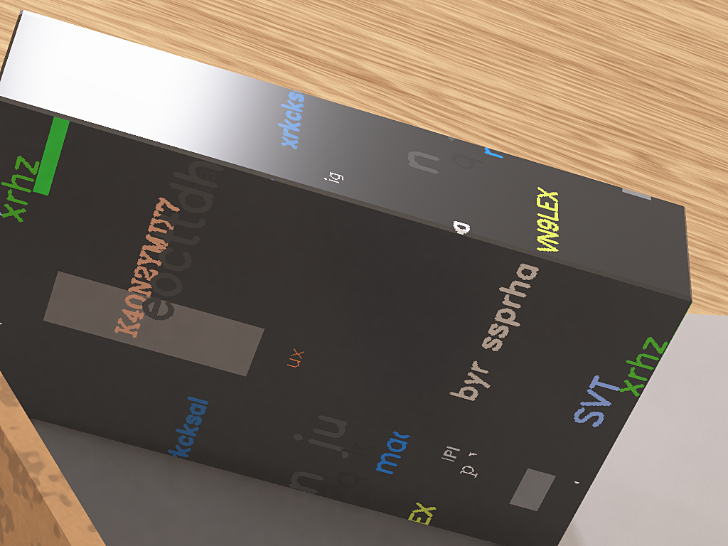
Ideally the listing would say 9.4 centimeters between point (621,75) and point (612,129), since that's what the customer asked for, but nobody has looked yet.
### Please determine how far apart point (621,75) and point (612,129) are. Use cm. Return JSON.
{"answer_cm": 9.8}

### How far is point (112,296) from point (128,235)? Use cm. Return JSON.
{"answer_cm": 2}

